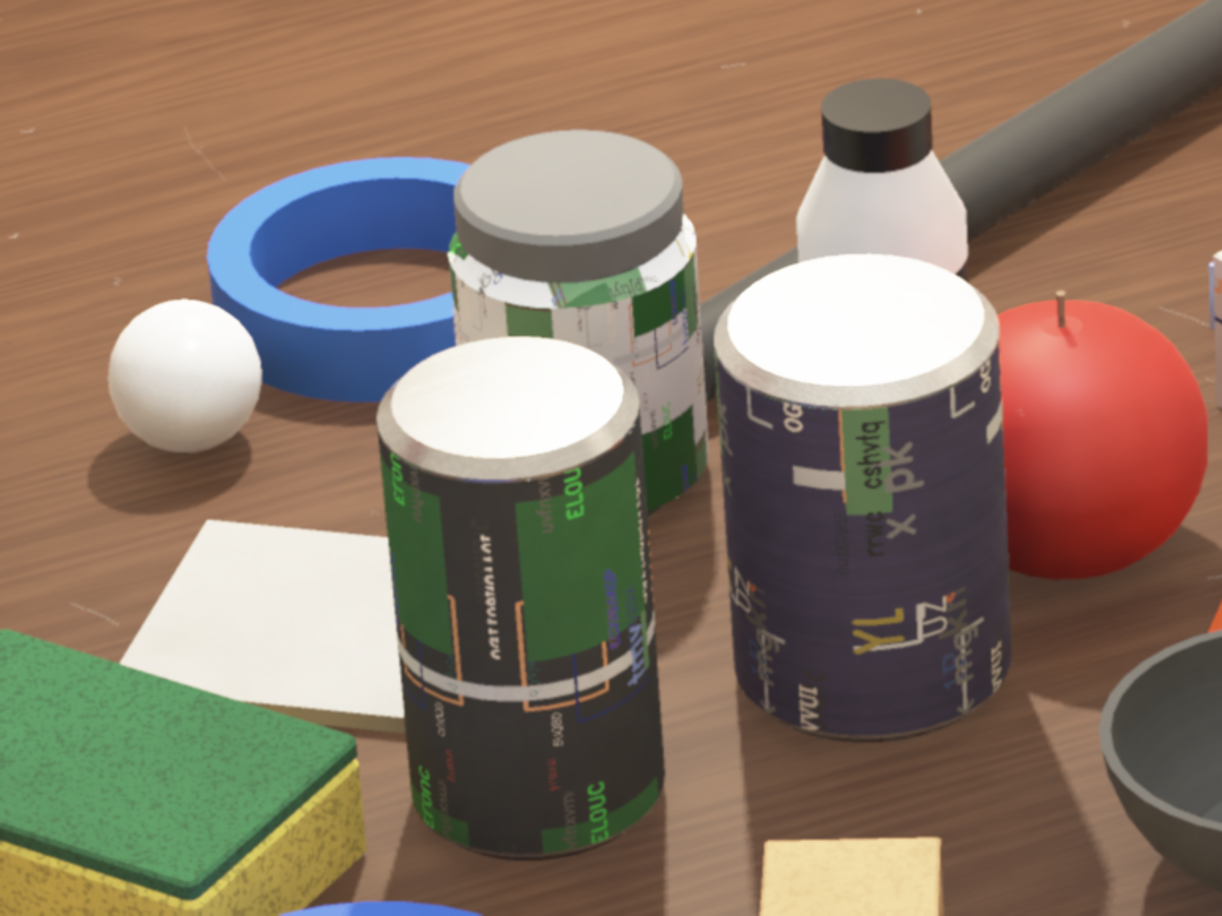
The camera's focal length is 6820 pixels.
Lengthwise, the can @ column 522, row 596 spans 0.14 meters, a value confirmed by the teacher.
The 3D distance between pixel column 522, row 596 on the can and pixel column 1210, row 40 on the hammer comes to 0.46 meters.
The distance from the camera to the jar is 1.93 meters.
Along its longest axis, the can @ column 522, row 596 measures 0.14 meters.
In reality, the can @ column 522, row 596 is 0.07 meters wide.
